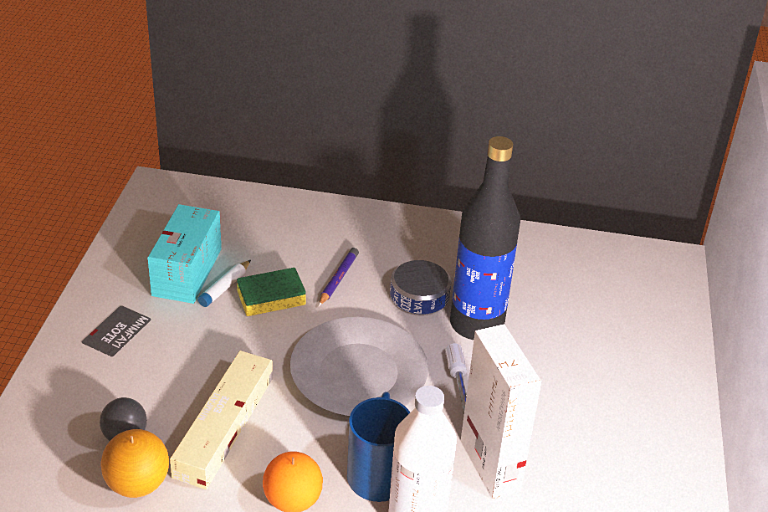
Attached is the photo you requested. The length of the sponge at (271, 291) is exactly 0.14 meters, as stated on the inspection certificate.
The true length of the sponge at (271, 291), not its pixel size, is 0.14 meters.
